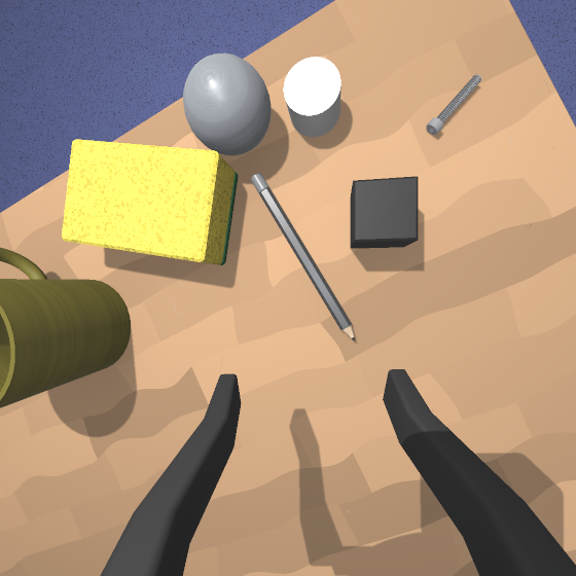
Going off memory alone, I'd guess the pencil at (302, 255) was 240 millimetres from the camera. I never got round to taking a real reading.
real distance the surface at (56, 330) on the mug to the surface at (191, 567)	222 millimetres
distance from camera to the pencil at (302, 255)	200 millimetres
